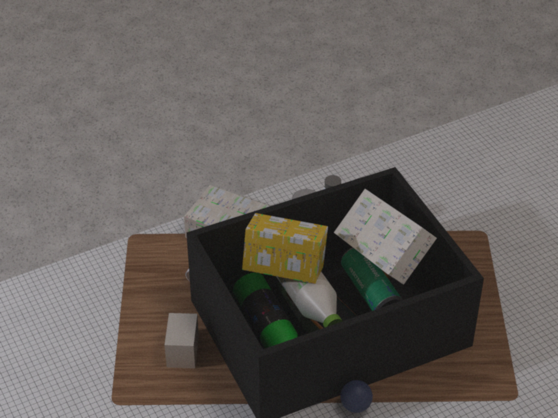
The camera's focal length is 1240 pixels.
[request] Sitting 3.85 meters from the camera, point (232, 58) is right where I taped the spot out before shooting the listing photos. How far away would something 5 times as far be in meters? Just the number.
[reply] 19.25
